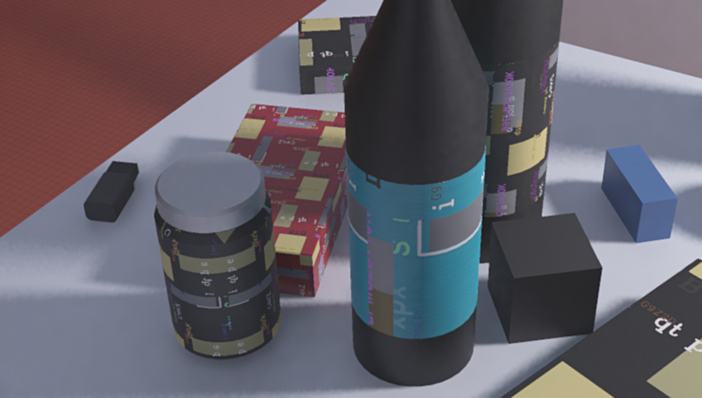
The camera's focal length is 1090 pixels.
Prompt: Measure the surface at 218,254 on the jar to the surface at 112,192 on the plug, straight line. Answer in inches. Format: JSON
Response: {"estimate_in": 7.9}

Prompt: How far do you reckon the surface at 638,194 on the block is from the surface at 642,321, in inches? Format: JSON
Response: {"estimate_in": 4.9}

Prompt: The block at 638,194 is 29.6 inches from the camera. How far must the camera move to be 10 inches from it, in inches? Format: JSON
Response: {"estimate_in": 19.6}

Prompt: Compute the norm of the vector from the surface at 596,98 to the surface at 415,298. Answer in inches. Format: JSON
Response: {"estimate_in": 14.6}

